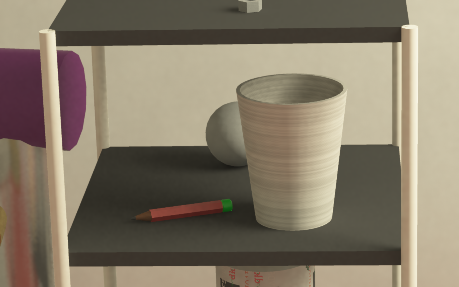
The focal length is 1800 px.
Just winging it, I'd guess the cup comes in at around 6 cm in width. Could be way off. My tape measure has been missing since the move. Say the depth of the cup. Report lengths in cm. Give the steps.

Actual size ~ 7.4 cm
Endpoints: (245, 152), (339, 152)
Apparent size = 339 - 245 = 94 px
Depth = focal length * actual size / apparent size = 1800 * 7.4 / 94 = 141.7 cm
